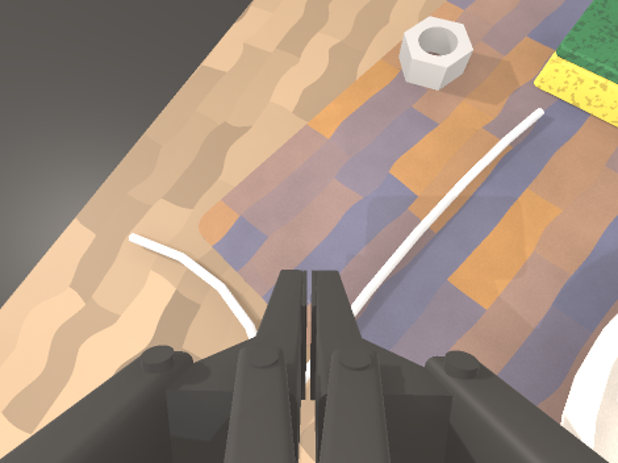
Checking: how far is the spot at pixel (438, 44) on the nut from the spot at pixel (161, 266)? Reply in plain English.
approx 7.6 inches
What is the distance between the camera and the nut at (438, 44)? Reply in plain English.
The nut at (438, 44) sits about 8.3 inches away.
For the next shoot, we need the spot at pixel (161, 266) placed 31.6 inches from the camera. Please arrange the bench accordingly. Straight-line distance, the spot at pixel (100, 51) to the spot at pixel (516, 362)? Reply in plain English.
About 51 inches apart.
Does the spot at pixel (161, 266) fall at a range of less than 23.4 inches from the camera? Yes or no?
Yes.
